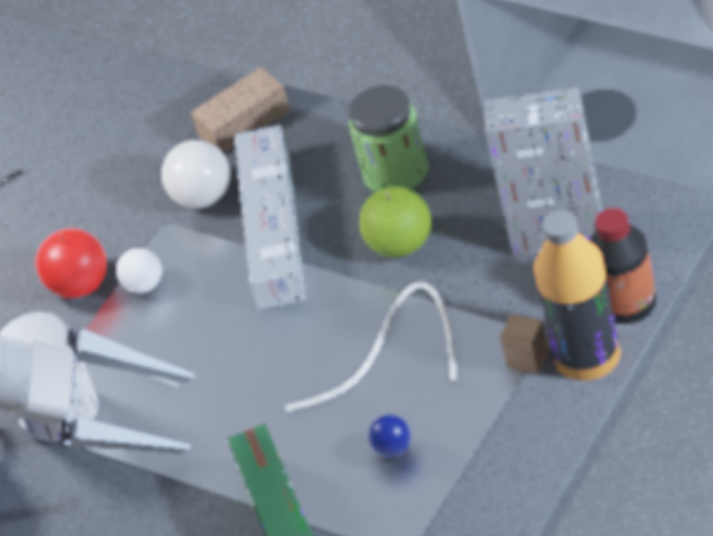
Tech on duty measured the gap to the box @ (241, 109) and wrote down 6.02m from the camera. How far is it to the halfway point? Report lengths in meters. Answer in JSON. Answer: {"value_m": 3.01}
